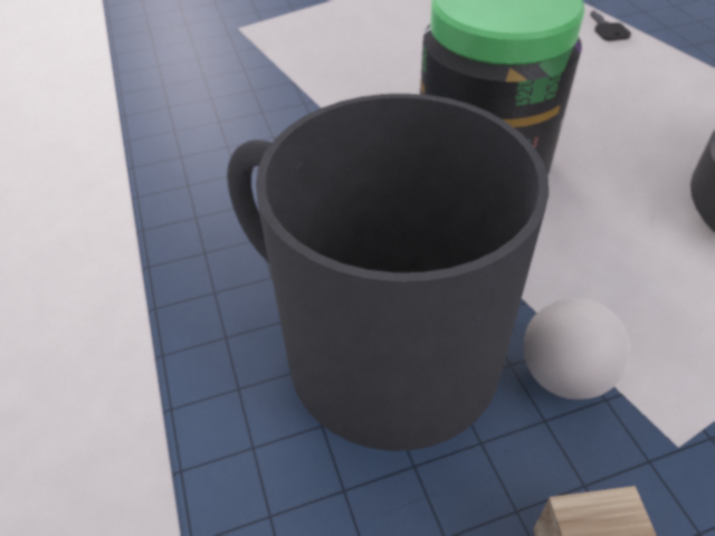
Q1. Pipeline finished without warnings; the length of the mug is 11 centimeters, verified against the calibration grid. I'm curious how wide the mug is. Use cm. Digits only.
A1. 7.6

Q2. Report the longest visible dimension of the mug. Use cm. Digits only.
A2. 11

